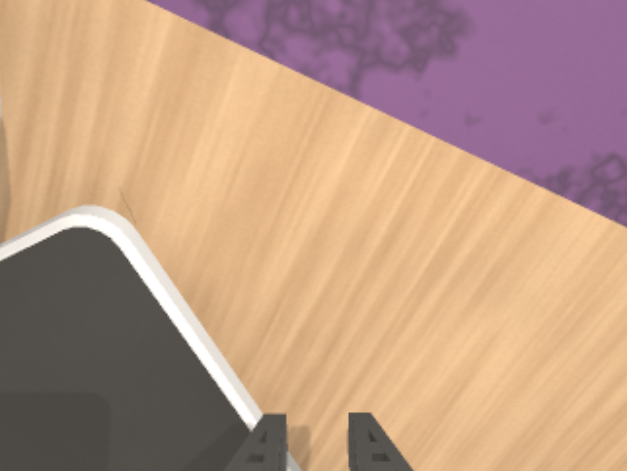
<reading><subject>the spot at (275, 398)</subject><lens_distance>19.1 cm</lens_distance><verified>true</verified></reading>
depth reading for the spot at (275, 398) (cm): 19.1
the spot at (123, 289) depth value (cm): 16.1
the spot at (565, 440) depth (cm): 19.7
